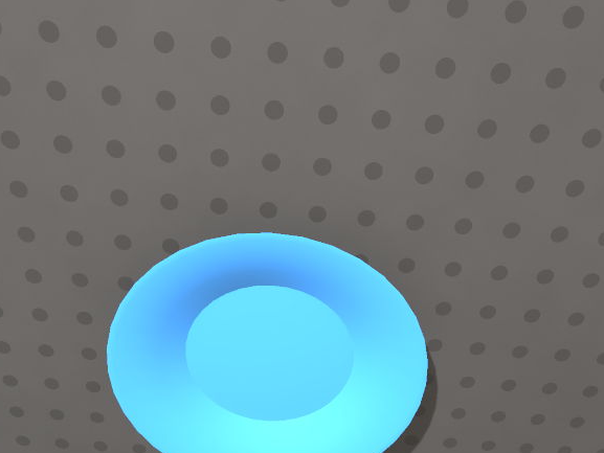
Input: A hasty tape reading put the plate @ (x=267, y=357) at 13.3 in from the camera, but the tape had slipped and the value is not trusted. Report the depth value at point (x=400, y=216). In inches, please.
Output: Close to 8 in.
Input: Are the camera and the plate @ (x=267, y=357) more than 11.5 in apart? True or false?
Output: False
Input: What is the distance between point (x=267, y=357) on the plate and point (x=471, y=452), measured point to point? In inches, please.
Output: Around 5.1 in, point to point.
